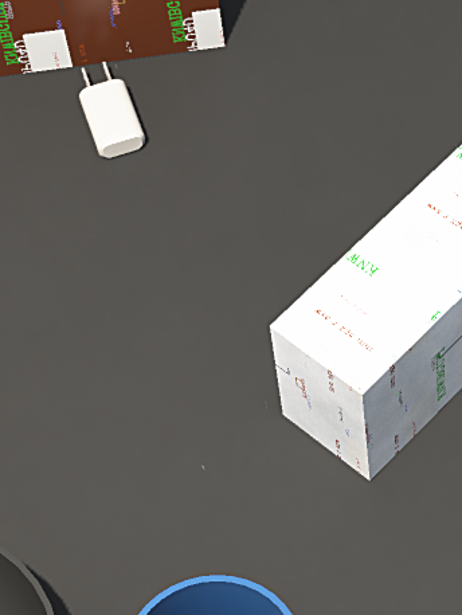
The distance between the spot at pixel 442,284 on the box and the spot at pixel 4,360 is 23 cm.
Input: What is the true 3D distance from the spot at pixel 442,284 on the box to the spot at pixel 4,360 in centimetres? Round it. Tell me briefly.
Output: Using the given value, 23 cm.
